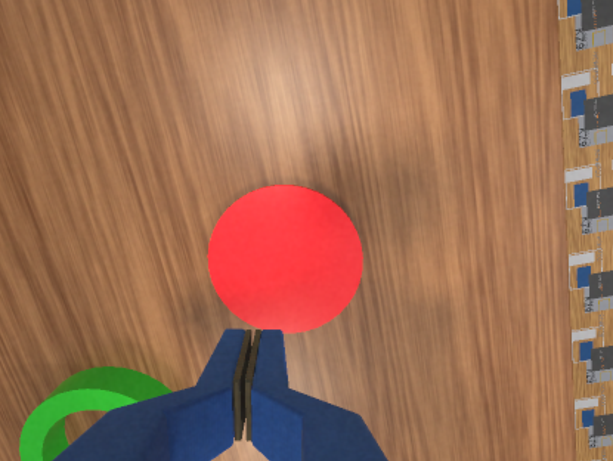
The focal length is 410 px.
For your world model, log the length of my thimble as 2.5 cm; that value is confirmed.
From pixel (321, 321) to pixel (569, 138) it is 92.7 cm.
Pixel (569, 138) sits 93 cm from the camera.
